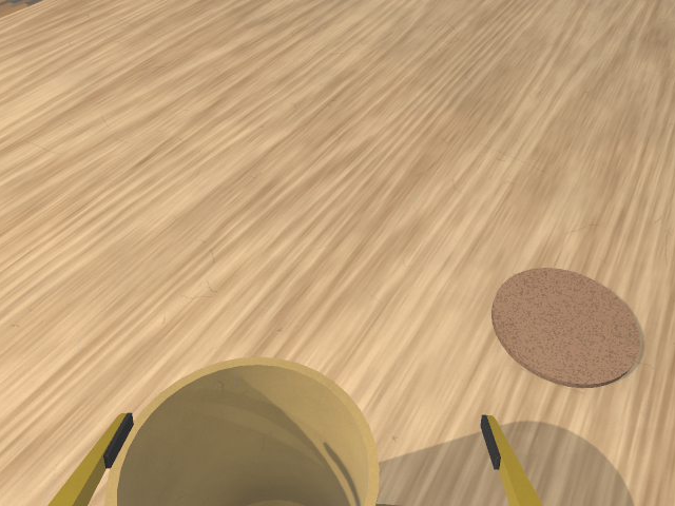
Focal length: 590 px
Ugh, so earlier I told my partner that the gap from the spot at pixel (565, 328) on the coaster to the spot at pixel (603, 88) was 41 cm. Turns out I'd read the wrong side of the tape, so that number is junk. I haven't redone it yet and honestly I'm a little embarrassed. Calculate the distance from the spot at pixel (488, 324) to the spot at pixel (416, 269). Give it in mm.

59 mm

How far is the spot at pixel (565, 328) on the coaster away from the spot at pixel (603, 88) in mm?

306 mm

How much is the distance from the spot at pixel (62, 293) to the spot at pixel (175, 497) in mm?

187 mm

